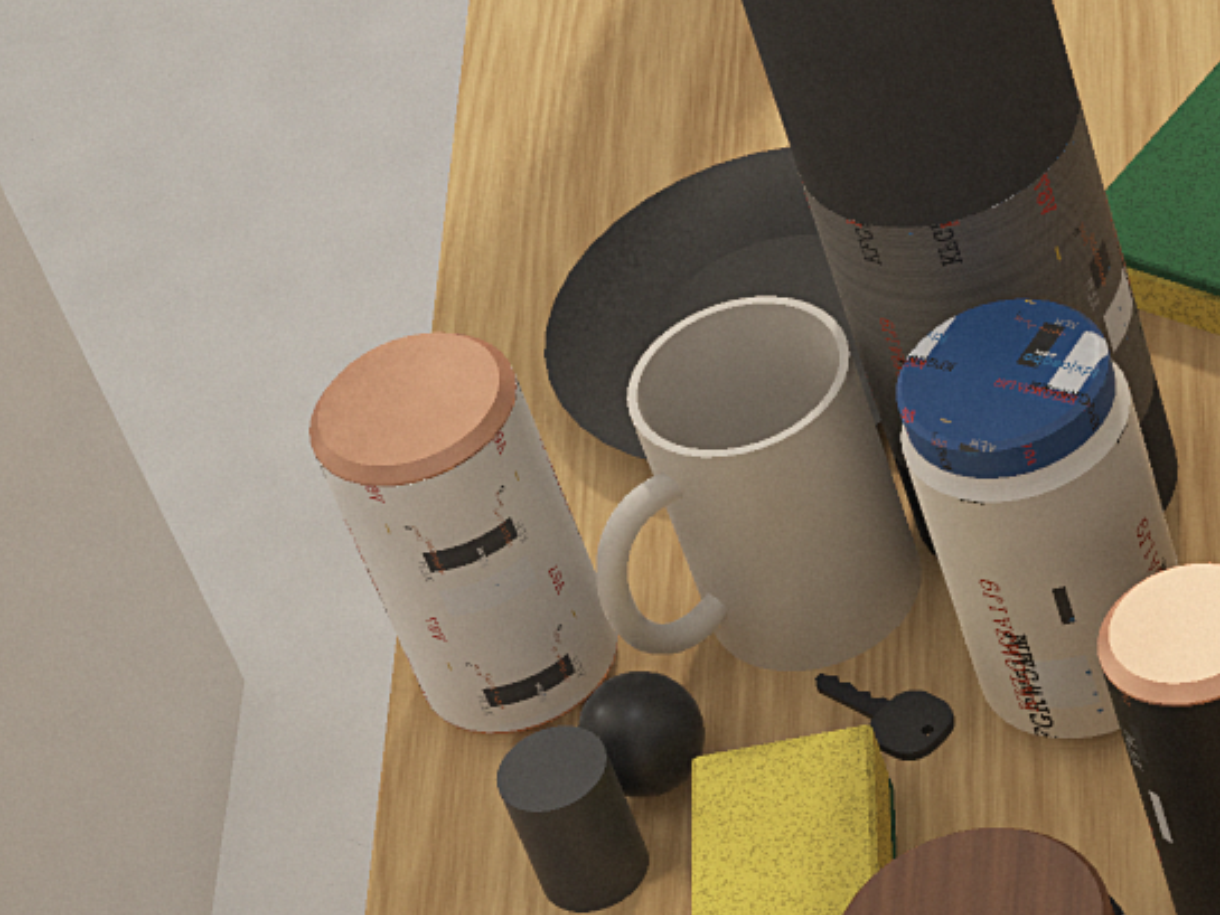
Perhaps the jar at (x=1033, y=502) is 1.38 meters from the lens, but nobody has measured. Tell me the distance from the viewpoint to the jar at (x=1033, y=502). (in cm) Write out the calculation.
Actual span ~ 6.9 cm
Endpoints: (935, 551), (1156, 485)
Span in the image = sqrt((1156 - 935)**2 + (551 - 485)**2) = 231 px
Focal length ~ 4890 px
Distance from the camera = focal length * actual span / span in the image = 4890 * 6.9 / 231 = 146.1 cm
